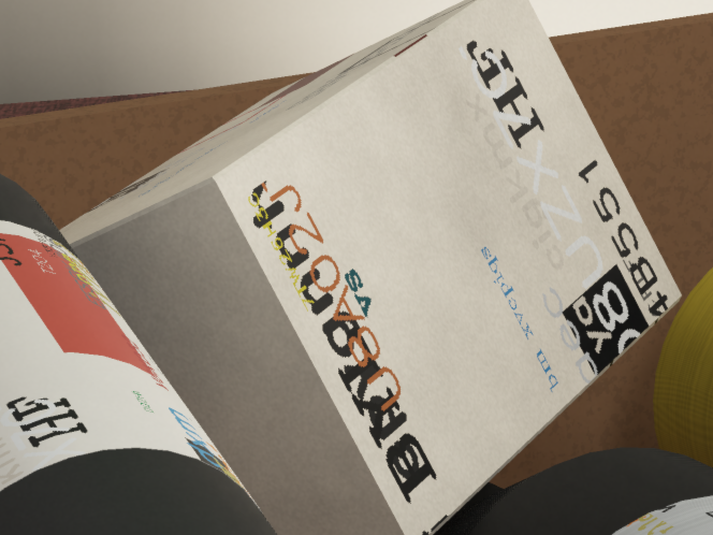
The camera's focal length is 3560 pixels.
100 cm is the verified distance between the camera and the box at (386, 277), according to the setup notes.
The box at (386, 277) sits 100 cm from the camera.
